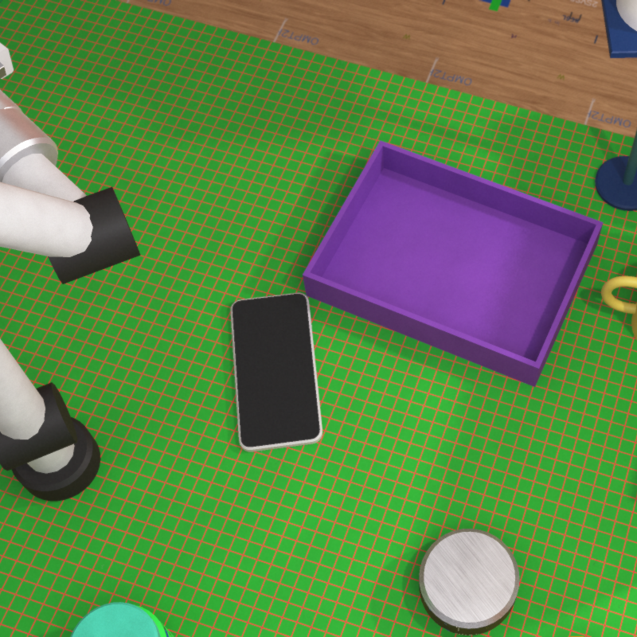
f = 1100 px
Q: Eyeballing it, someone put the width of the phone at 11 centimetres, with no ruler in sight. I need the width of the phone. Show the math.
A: Depth: about 103.7 cm
Opposite edges: (234, 376), (315, 368)
Span in pixels = sqrt((315 - 234)^2 + (376 - 368)^2) = 81 px
True span = depth * span in pixels / focal length = 103.7 * 81 / 1100 = 7.6 cm
